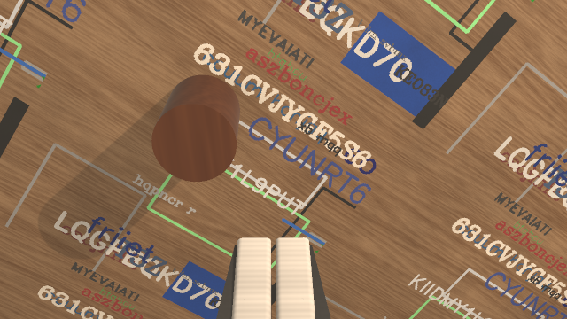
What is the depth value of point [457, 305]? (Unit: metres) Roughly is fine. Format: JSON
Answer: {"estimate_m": 0.38}
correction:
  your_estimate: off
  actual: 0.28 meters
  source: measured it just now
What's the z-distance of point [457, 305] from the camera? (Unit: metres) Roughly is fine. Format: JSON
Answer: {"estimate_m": 0.28}
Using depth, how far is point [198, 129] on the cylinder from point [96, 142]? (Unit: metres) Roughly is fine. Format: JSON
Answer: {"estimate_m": 0.06}
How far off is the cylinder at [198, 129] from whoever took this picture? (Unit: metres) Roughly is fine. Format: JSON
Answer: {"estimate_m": 0.19}
